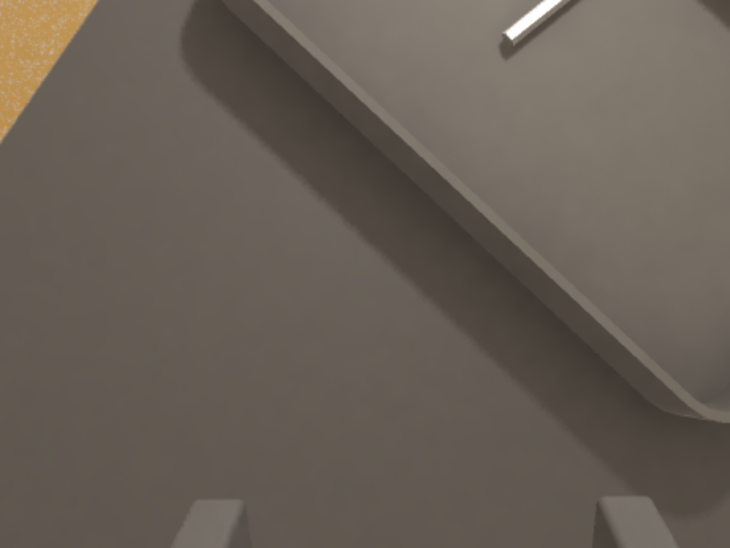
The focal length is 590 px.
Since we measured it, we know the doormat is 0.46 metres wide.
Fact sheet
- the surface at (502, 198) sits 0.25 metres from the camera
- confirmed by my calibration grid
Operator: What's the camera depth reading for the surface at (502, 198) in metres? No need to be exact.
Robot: 0.25 metres
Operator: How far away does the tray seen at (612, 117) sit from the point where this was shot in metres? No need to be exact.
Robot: Approx. 0.26 metres
